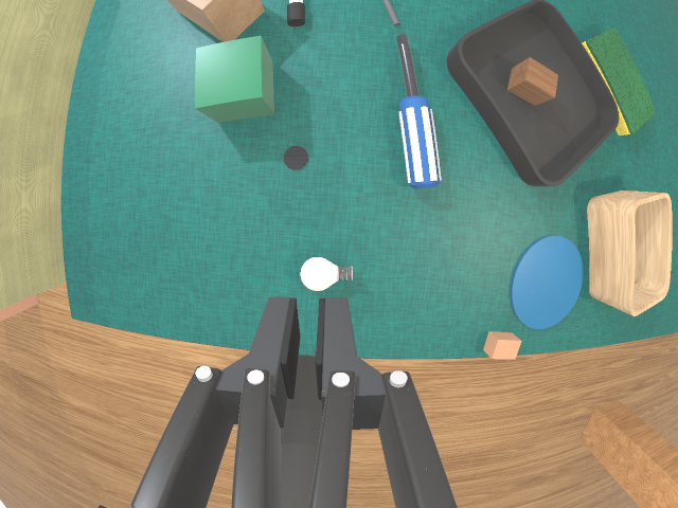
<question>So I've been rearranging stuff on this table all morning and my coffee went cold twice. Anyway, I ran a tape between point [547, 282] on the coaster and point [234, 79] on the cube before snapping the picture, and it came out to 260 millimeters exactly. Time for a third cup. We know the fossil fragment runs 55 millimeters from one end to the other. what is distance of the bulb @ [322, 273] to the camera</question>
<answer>190 millimeters</answer>
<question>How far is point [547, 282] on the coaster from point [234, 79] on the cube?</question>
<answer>260 millimeters</answer>
